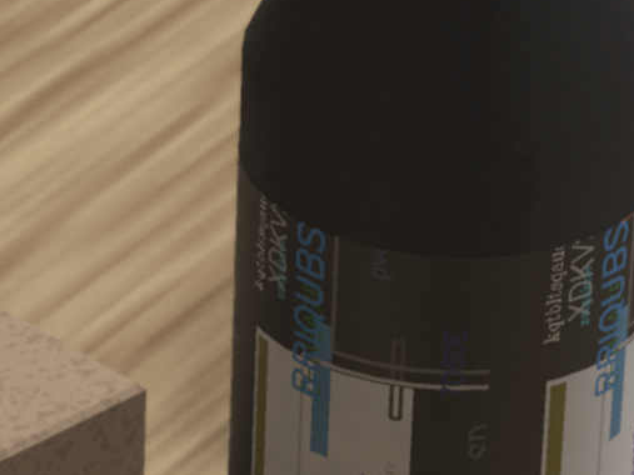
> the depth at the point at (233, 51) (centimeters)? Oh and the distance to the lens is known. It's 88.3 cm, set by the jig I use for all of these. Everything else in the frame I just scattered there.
88.3 cm from the camera.
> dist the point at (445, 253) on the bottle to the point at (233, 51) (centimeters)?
It comes to 20.2 cm.
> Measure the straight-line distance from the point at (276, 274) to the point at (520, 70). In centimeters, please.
Straight line: 4 cm.
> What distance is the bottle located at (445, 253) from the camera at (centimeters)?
The camera is 68.4 cm from the bottle located at (445, 253).
